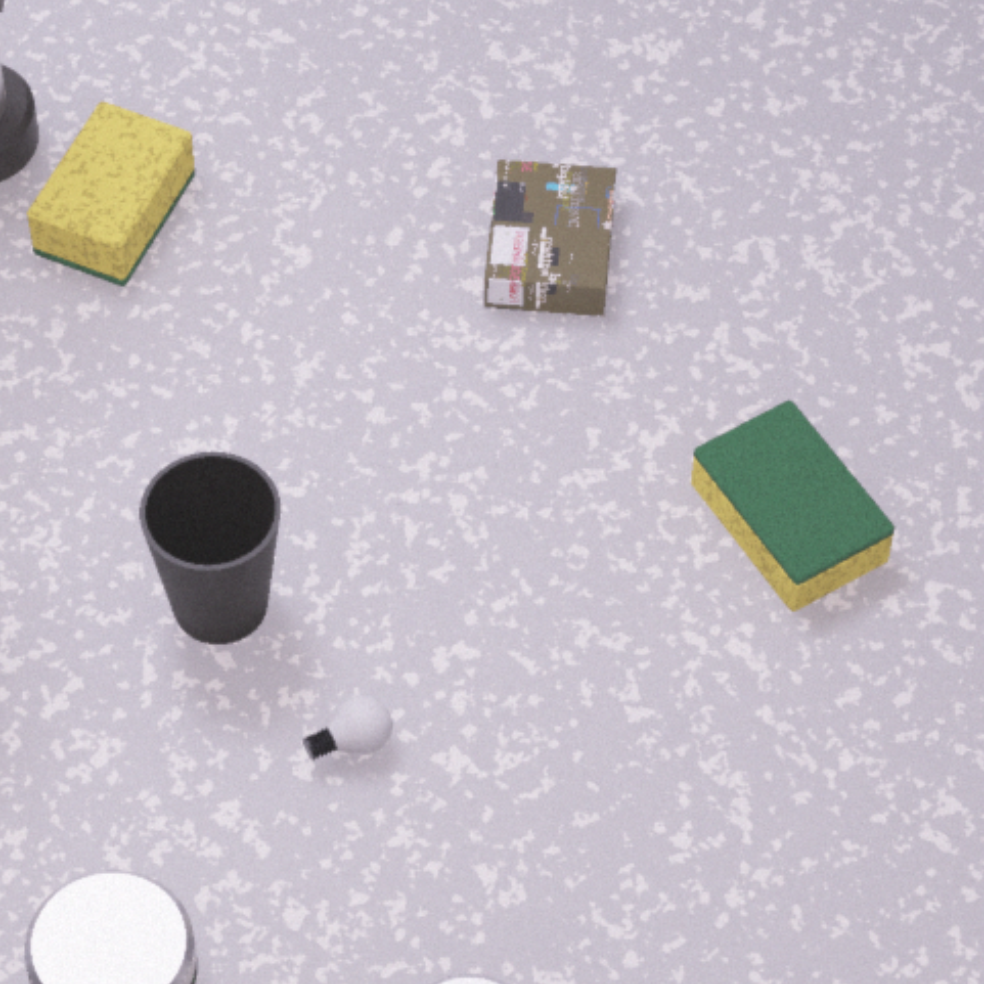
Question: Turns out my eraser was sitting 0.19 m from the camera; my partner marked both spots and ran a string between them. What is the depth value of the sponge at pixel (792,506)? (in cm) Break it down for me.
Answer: Physical span ≈ 10.7 cm
Endpoints: (732, 428), (851, 580)
Apparent span = sqrt((851 - 732)^2 + (580 - 428)^2) = 193 px
Focal length ≈ 3350 px
Distance = focal length * physical span / apparent span = 3350 * 10.7 / 193 = 185.7 cm
